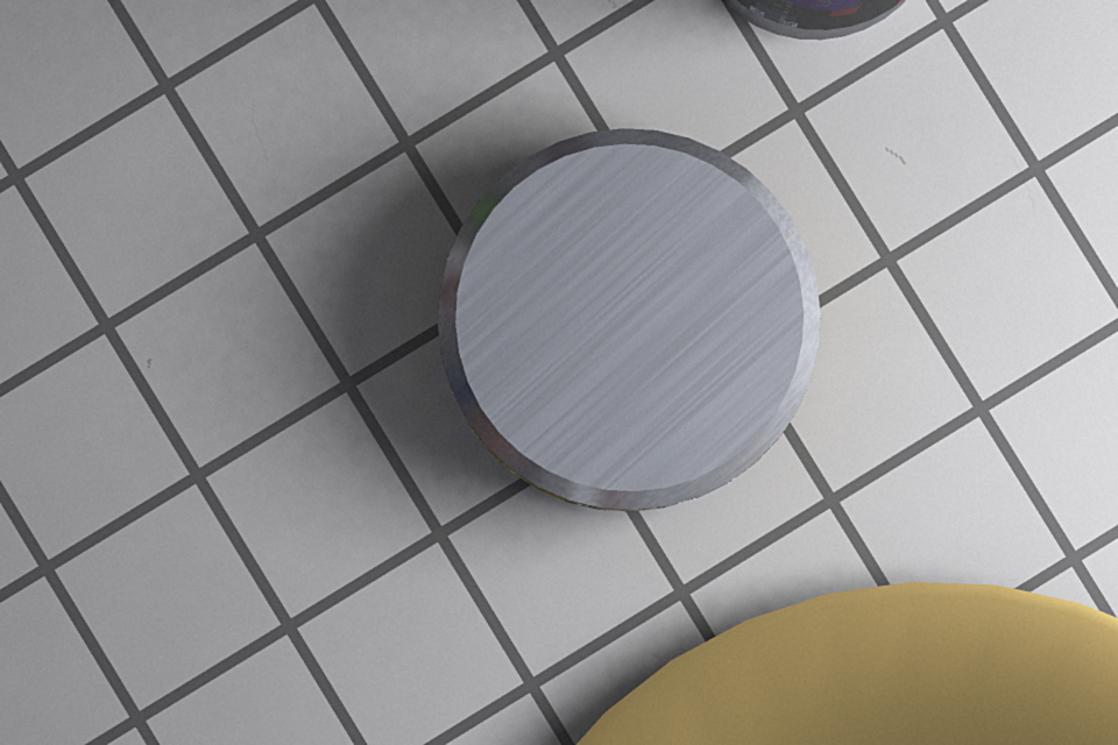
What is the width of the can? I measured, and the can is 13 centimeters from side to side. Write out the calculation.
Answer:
Real span = 13.0 cm (as stated)
There's nothing to calculate: the width is 13.0 cm.
